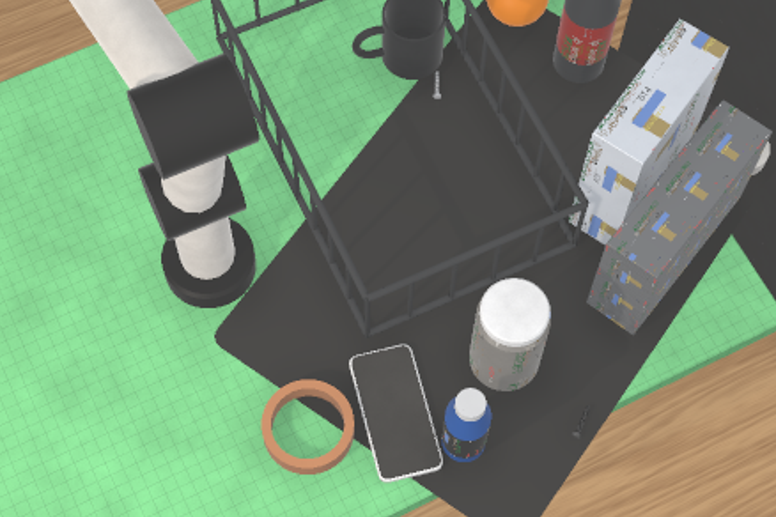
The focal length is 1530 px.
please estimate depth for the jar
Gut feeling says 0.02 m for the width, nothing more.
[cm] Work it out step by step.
True span ≈ 7.1 cm
Edge pixels: (473, 327), (544, 341)
Span in pixels = √((544 - 473)² + (341 - 327)²) = 72 px
Depth = focal length × true span / span in pixels = 1530 × 7.1 / 72 = 150.9 cm
